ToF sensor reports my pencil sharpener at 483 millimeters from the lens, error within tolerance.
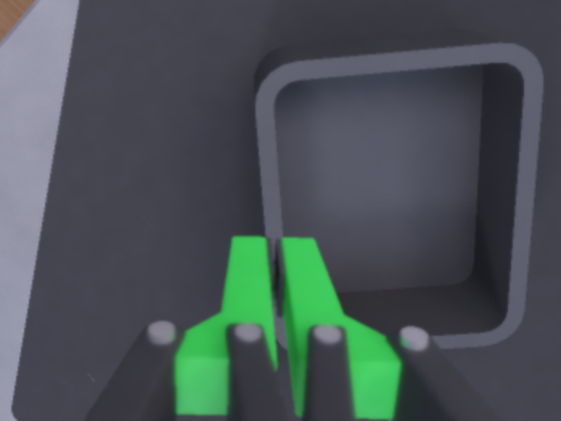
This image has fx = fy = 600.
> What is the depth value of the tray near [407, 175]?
280 millimeters.
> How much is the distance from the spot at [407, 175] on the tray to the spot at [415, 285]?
57 millimeters.
